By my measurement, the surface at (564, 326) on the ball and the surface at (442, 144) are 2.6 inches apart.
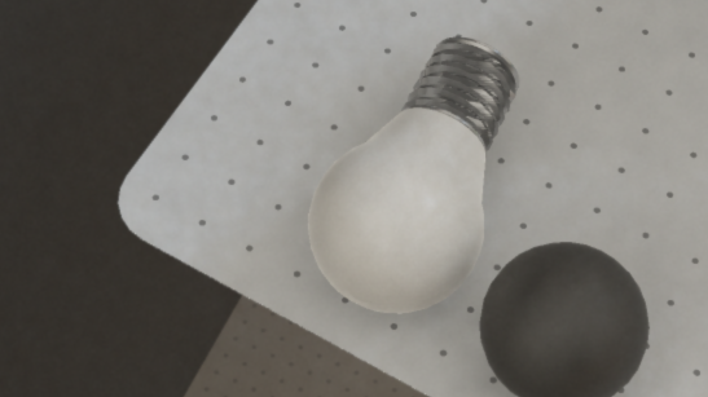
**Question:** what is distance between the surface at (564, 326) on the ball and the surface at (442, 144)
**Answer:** 2.6 inches

